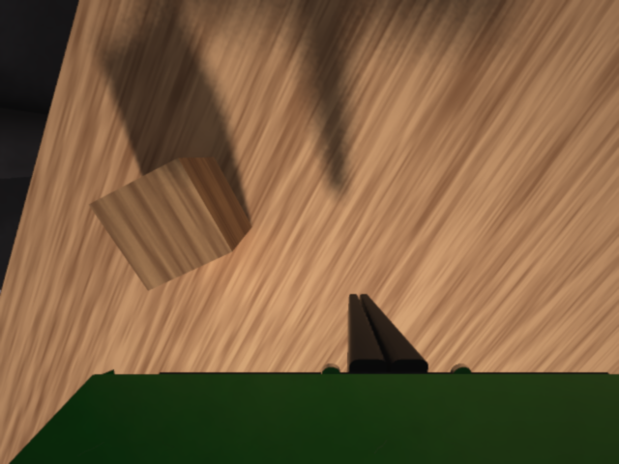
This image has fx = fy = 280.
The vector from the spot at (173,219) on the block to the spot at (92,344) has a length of 12.1 cm.
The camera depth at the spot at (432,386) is 6.5 cm.
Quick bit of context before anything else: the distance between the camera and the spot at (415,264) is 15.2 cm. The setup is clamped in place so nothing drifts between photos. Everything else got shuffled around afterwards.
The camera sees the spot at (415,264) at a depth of 15.2 cm.
